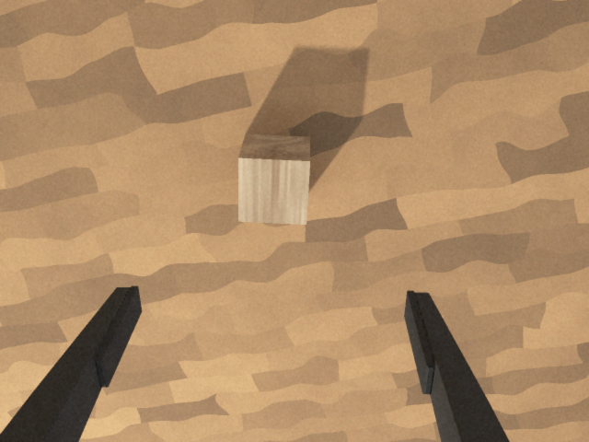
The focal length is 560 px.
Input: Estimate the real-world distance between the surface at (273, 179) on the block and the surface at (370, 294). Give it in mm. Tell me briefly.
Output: roughly 93 millimetres
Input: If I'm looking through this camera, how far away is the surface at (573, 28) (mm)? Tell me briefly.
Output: 223 millimetres or so.
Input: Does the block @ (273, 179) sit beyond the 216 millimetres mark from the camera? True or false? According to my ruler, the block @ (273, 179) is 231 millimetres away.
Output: true
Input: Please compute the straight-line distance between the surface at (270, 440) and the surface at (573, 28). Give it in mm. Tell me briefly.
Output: I get 276 millimetres.
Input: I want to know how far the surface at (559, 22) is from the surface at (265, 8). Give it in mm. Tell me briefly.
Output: I get 119 millimetres.
